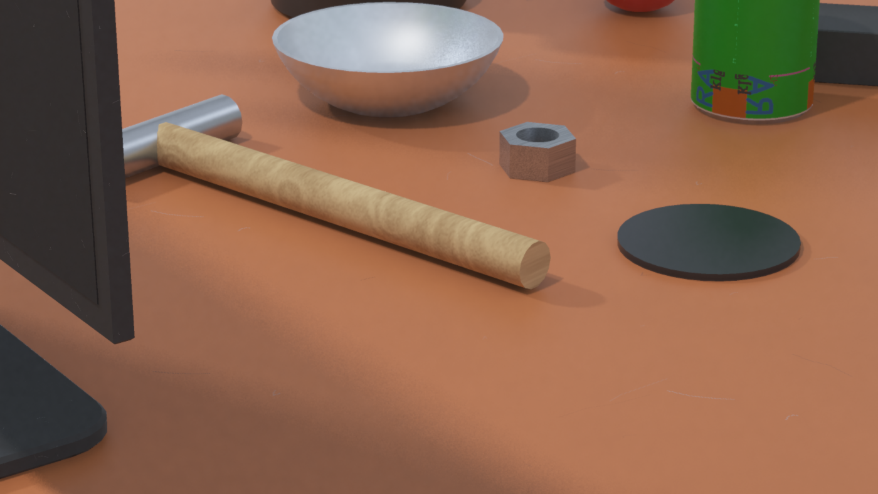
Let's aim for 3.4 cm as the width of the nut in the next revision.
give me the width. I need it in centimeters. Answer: about 4.3 cm
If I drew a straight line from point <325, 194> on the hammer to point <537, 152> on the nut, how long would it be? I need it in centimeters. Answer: about 13.4 cm
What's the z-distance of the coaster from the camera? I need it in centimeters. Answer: about 117.7 cm
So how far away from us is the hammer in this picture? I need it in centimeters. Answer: about 119.7 cm
